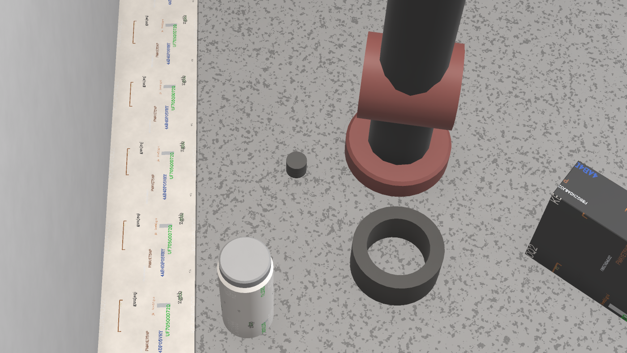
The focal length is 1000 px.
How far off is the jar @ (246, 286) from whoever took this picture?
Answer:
106.3 centimetres.
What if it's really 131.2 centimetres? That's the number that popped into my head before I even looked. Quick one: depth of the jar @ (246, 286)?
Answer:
106.3 centimetres.
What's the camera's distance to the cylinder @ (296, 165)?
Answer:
128.4 centimetres.
